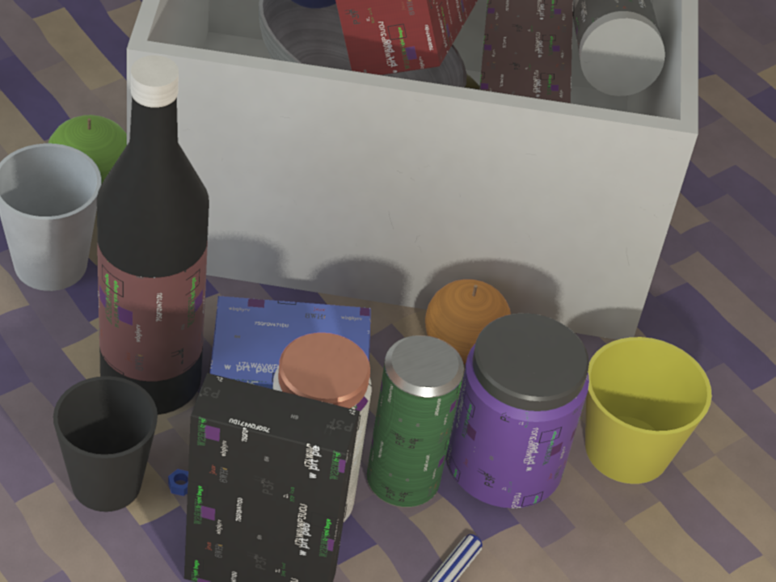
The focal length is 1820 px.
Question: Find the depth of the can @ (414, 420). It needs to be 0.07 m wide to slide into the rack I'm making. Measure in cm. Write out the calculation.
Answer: Physical span ≈ 5.1 cm
Endpoints: (376, 415), (451, 427)
Span in the image = √((451 − 376)² + (427 − 415)²) = 76 px
Distance = focal length × physical span ÷ span in the image = 1820 × 5.1 ÷ 76 = 122.1 cm
